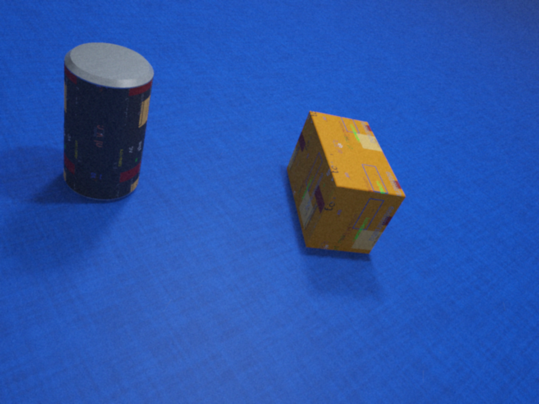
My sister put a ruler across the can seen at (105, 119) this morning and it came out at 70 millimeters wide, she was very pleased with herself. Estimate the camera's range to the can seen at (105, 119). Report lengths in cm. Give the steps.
Physical span ≈ 7.0 cm, as given
Edge pixels: (64, 121), (147, 121)
Span in the image = 147 − 64 = 83 px
Focal length ≈ 460 px
Depth = focal length × physical span ÷ span in the image = 460 × 7.0 ÷ 83 = 38.8 cm
